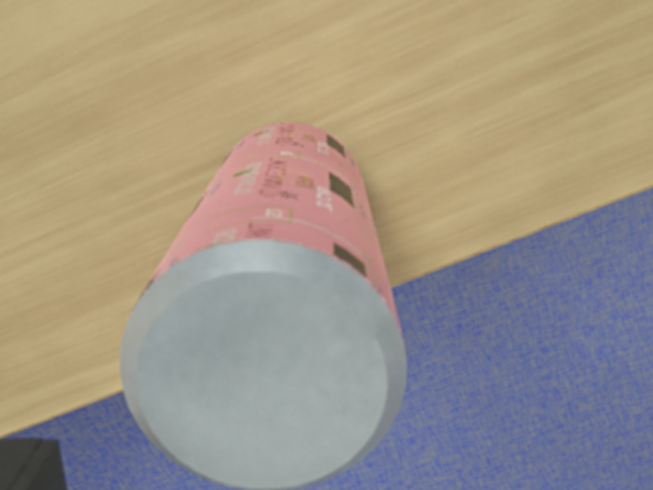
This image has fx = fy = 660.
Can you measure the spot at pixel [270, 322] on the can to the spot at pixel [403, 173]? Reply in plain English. Around 5.5 in.
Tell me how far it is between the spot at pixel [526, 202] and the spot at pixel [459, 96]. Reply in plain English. About 1.9 in.
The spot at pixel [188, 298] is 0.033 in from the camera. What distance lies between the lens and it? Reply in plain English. Roughly 4.4 in. The 0.033 in figure must have the wrong number or unit.
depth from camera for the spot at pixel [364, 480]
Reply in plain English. It's roughly 41.4 in from the lens.
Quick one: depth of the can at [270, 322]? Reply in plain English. 4.5 in from the camera.
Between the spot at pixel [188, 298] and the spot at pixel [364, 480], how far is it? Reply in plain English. It comes to 39.8 in.
